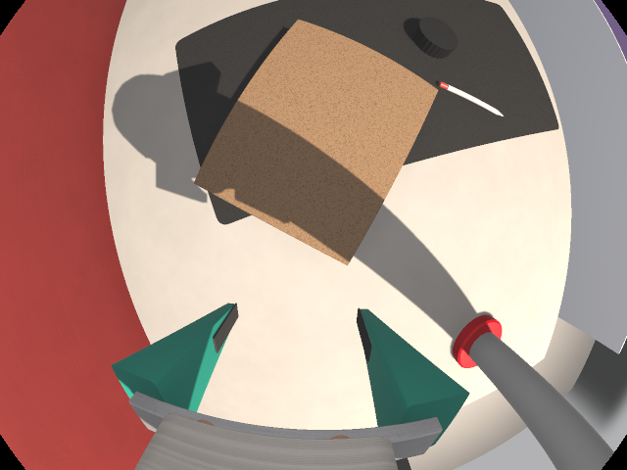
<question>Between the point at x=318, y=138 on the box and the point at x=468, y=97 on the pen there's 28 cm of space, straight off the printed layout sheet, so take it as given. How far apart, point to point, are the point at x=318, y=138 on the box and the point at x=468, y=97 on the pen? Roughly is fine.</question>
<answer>It comes to 28 cm.</answer>
